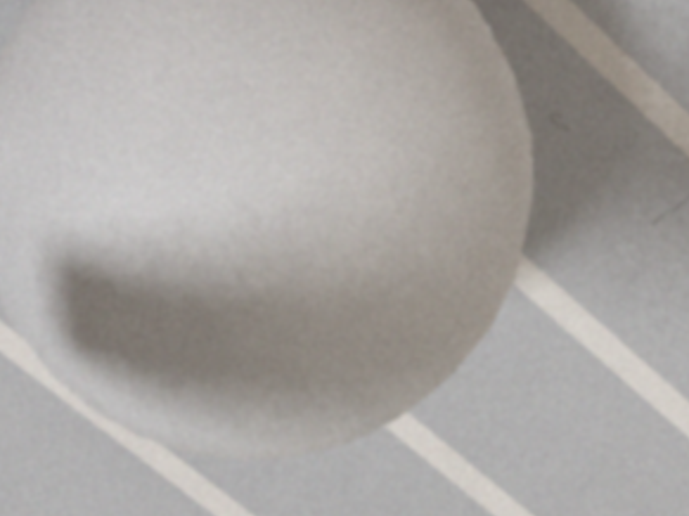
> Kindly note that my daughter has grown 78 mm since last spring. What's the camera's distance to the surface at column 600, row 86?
194 mm
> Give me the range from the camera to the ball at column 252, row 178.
129 mm
